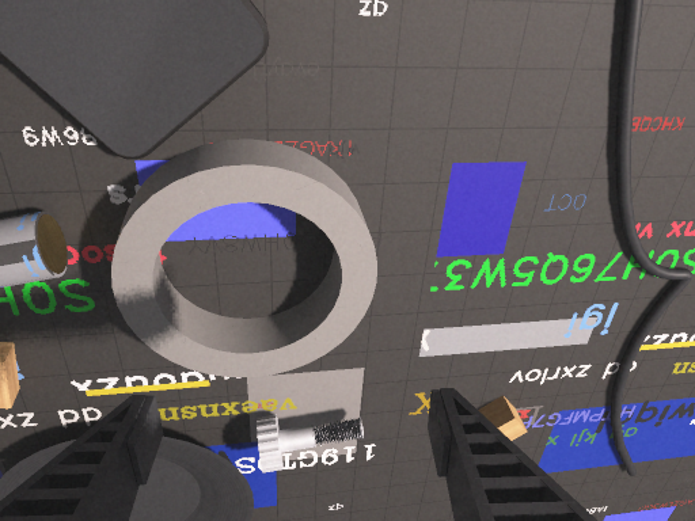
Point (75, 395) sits 10.9 in from the camera.
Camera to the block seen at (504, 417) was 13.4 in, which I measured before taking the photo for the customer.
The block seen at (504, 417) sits 13.4 in from the camera.
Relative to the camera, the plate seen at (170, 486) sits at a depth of 13.4 in.
